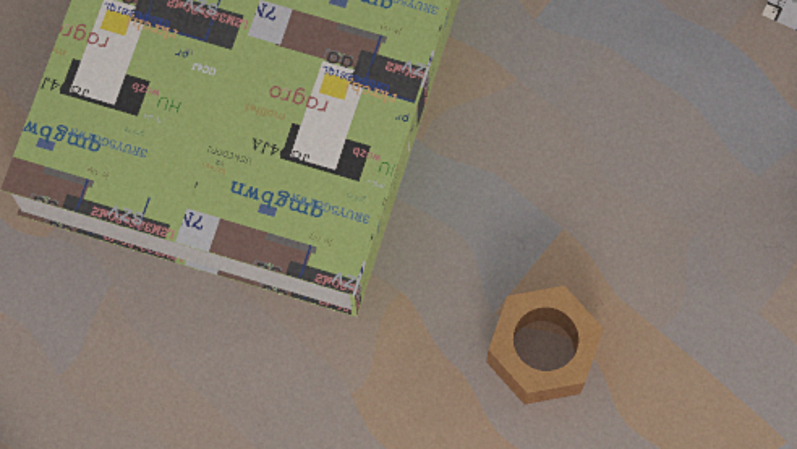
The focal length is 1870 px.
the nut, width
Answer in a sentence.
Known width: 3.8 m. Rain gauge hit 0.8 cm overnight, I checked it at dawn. About 3.8 cm, going by the photo. Is 3.8 m a typo?
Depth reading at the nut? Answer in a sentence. It's about 71.3 cm away.
